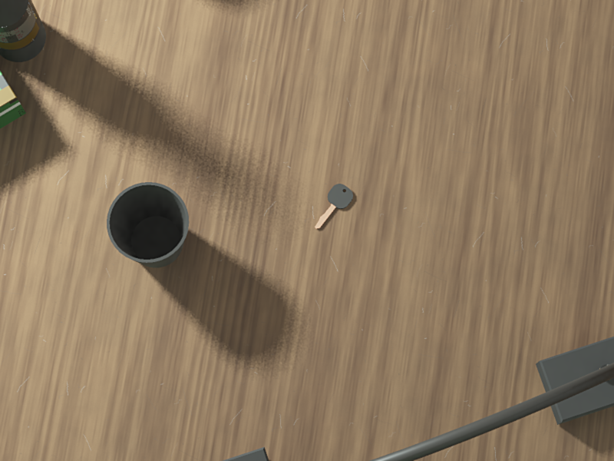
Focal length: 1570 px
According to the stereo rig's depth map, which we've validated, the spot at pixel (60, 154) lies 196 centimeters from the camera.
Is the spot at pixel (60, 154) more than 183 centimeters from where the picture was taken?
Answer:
Yes
